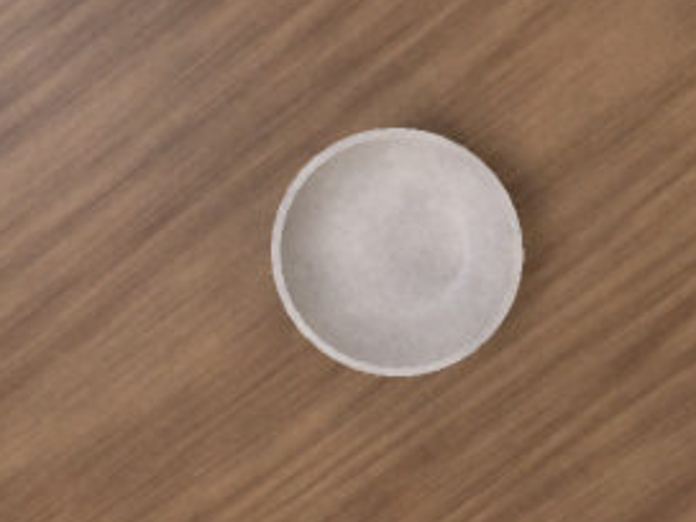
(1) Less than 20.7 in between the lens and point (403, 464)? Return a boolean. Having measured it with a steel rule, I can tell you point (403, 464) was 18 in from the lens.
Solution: True
